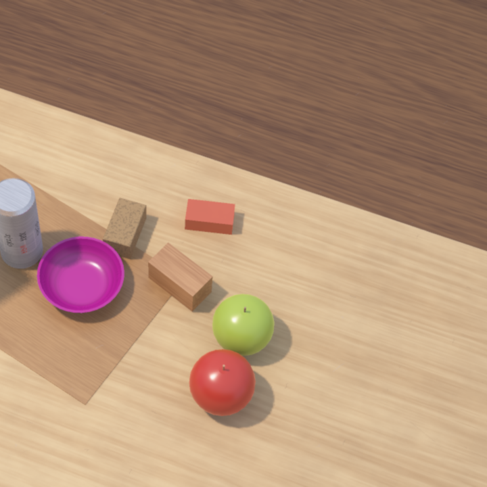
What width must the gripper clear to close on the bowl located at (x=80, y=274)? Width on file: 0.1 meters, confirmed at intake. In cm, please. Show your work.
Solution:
Real size = 10.0 cm (from the question)
Answer: 10.0 cm
